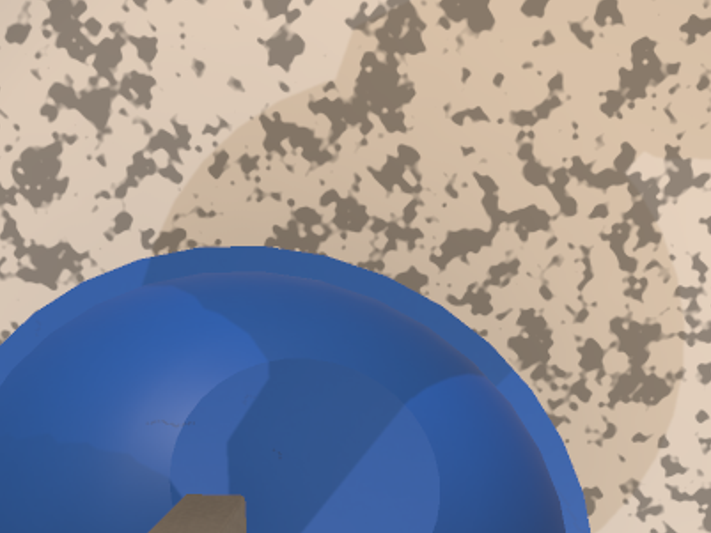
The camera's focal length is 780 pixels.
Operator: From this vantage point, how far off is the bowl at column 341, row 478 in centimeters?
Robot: About 12.2 centimeters
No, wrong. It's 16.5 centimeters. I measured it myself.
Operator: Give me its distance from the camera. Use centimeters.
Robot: 16.5 centimeters
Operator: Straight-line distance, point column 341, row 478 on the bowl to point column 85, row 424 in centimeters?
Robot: About 5.1 centimeters
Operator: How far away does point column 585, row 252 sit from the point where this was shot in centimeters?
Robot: About 15.5 centimeters
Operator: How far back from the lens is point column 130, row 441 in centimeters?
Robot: About 16.6 centimeters
